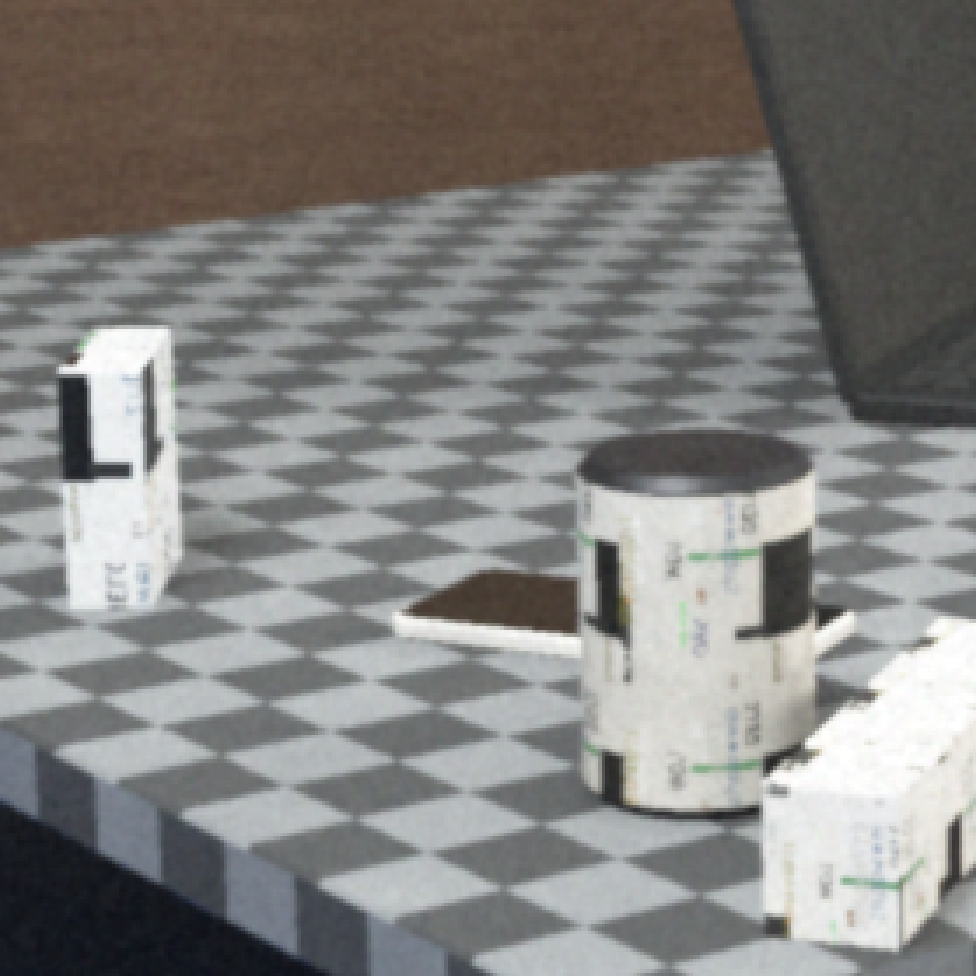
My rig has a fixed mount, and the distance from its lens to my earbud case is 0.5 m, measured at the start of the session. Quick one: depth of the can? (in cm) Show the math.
Actual size ≈ 7.2 cm
Edge pixels: (582, 626), (813, 626)
Size in pixels = 813 - 582 = 231 px
Focal length ≈ 4000 px
Depth = focal length · actual size / size in pixels = 4000 · 7.2 / 231 = 124.7 cm
